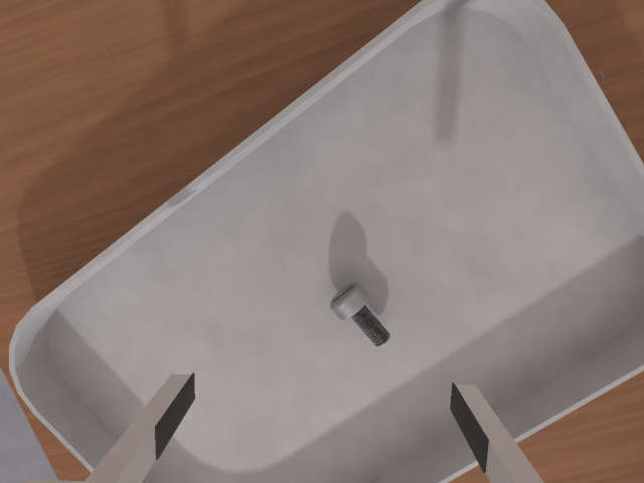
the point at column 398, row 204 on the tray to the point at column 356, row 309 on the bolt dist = 5.6 centimeters
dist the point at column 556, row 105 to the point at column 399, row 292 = 11.6 centimeters
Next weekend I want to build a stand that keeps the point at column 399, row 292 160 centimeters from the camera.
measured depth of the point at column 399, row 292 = 21.4 centimeters
